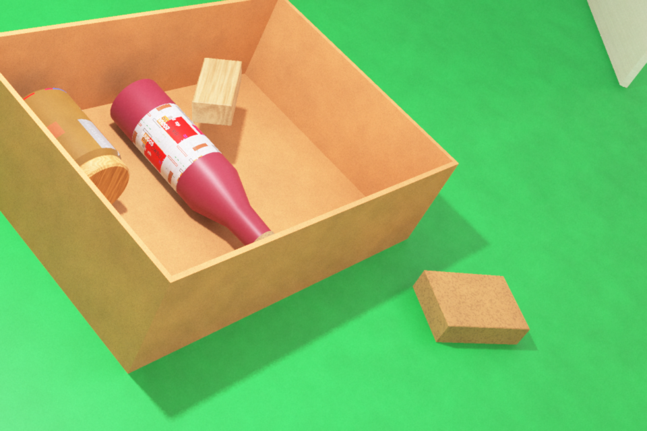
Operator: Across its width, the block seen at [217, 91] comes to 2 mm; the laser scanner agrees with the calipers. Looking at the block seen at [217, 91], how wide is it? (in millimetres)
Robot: That 2 mm doesn't fit this picture. I'd estimate 45 mm.
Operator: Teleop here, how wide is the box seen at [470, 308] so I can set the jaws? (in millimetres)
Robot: 112 mm.
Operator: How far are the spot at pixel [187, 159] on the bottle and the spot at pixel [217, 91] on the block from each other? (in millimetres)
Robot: 90 mm.
